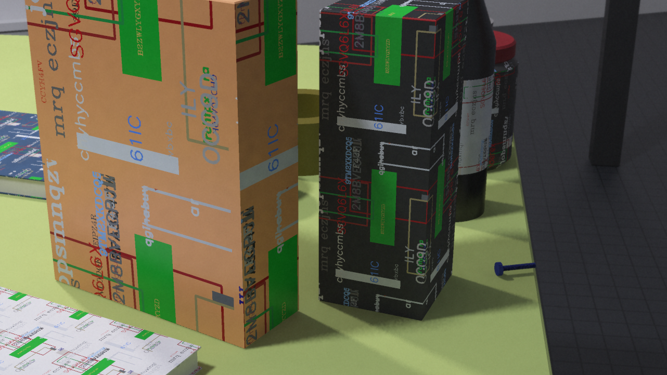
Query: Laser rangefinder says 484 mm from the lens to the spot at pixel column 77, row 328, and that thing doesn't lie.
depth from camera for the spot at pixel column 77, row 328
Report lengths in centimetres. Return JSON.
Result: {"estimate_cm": 48.4}
